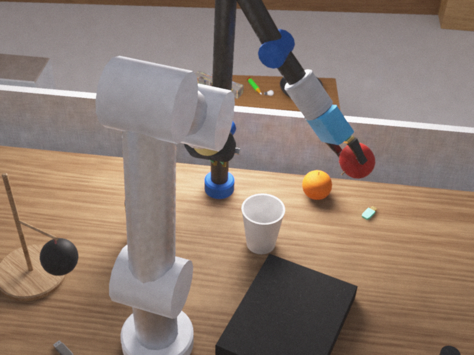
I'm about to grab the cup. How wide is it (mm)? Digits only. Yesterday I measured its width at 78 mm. 78
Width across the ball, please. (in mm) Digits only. 68
